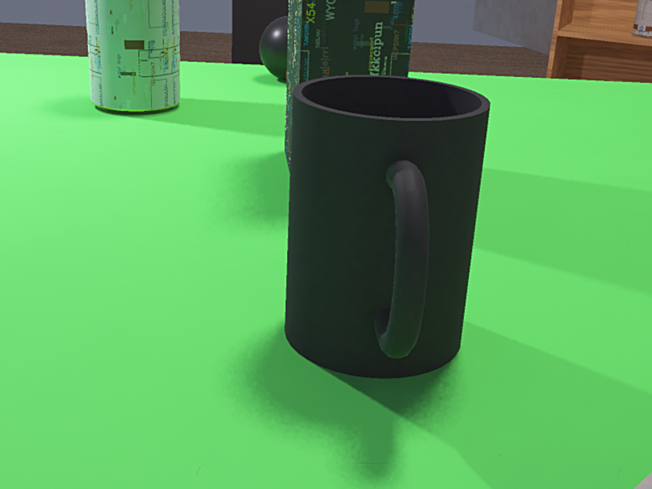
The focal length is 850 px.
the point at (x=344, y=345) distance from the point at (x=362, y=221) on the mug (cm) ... 4.8
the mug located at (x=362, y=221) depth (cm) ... 28.2
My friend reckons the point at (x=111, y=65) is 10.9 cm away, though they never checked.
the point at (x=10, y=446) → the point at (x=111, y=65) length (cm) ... 40
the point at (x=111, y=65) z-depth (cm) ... 60.6
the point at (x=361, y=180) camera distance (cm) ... 27.7
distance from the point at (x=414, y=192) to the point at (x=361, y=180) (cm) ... 3
